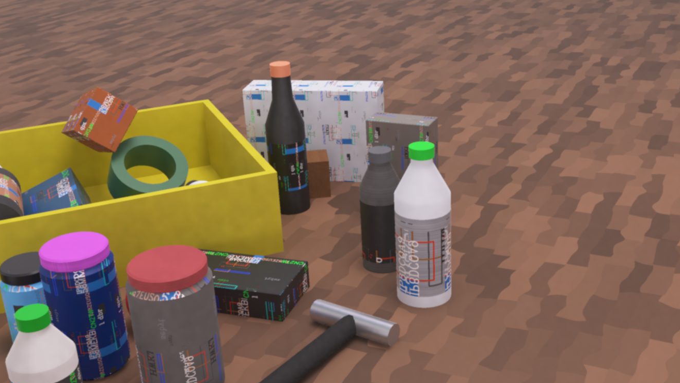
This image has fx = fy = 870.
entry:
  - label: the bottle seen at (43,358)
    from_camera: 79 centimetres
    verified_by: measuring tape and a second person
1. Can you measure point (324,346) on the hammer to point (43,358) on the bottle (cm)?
30.1
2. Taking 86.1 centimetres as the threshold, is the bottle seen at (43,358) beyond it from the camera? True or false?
false
